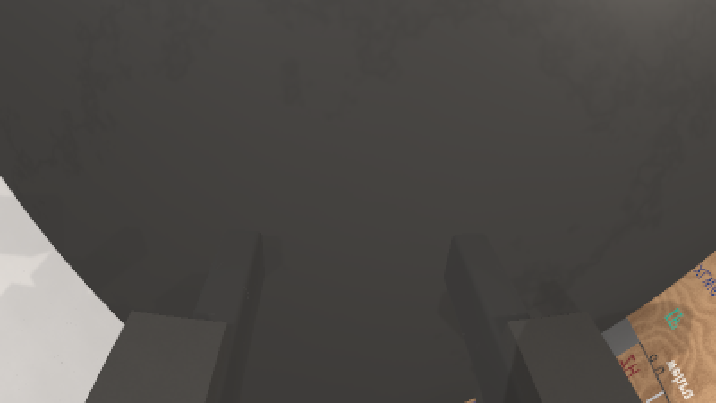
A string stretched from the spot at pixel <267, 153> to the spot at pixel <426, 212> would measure 9 cm.
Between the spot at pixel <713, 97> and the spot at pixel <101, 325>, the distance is 56 cm.
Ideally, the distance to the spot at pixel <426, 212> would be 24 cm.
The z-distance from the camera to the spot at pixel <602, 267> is 23 cm.
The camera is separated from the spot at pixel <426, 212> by 23 cm.
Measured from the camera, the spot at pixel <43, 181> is 26 cm away.
